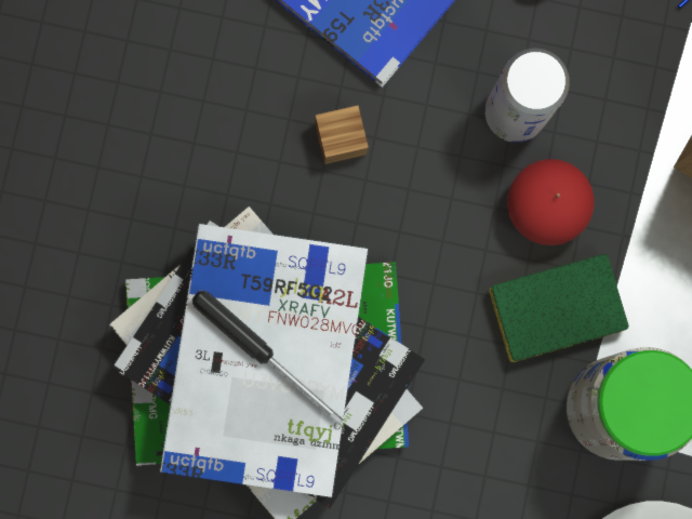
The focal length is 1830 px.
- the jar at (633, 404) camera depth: 4.5 feet.
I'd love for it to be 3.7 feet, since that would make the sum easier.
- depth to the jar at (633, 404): 4.5 feet.
